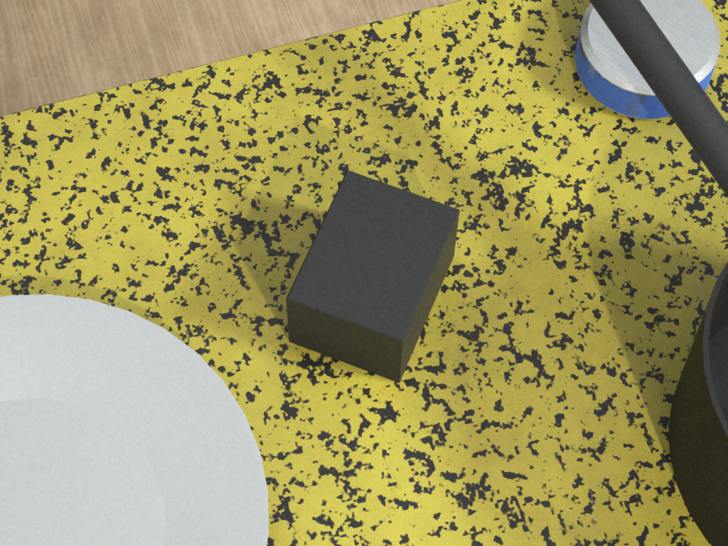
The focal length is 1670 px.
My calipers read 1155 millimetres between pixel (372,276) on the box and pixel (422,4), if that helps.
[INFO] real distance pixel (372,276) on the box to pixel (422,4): 1155 millimetres
